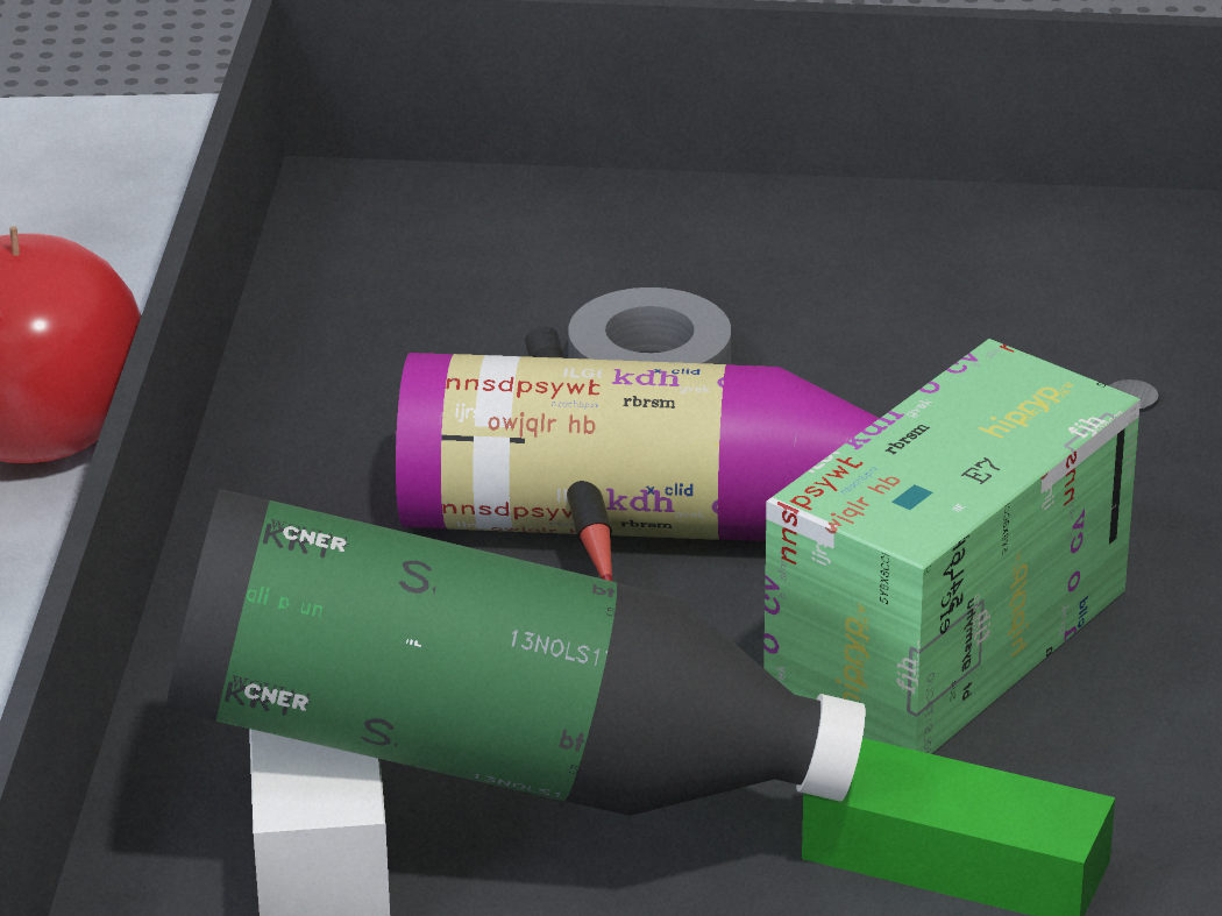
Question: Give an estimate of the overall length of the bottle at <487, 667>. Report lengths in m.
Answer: 0.201 m.

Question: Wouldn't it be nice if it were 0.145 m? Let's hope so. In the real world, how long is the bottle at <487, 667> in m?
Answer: 0.201 m.

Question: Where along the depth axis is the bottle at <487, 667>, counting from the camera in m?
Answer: 1.124 m.

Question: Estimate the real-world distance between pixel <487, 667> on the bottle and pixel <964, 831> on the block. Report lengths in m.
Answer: 0.153 m.

